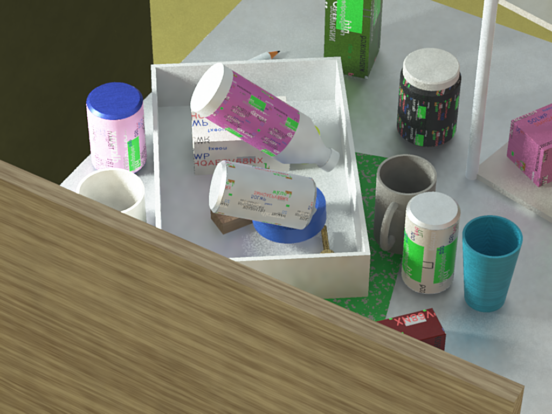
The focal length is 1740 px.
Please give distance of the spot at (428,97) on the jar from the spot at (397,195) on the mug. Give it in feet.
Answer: 0.7 ft
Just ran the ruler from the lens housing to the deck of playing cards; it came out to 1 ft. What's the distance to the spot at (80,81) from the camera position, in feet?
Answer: 9.4 ft
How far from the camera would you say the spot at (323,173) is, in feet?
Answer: 7.7 ft
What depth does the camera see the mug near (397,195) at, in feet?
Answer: 7.1 ft
